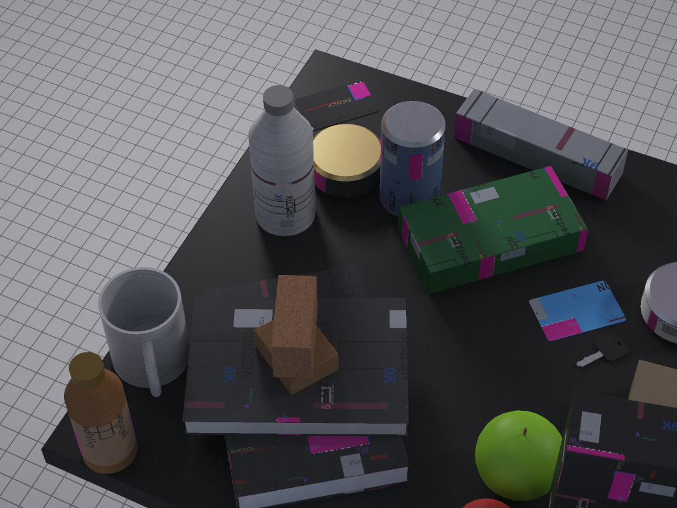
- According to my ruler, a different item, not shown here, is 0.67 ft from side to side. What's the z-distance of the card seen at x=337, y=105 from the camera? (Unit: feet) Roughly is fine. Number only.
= 5
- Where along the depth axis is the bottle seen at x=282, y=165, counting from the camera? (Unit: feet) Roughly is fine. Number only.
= 4
